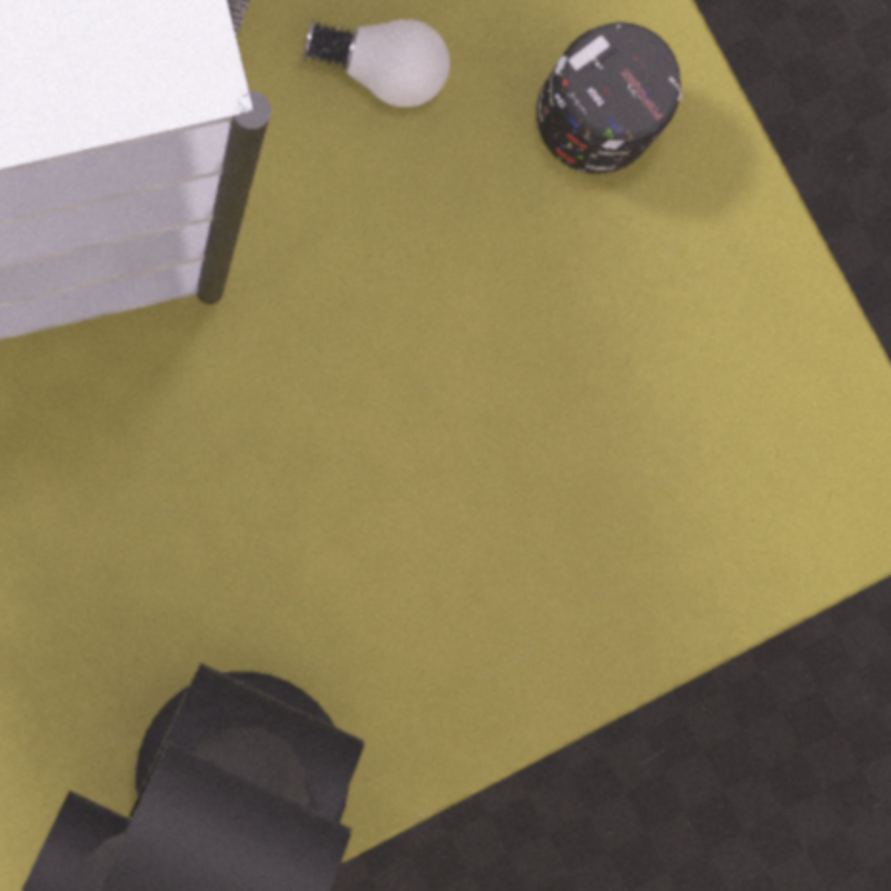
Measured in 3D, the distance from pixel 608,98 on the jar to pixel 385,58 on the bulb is 0.4 ft.
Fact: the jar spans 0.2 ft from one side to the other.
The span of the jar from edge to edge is 0.2 ft.
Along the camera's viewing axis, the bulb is 6.6 ft out.
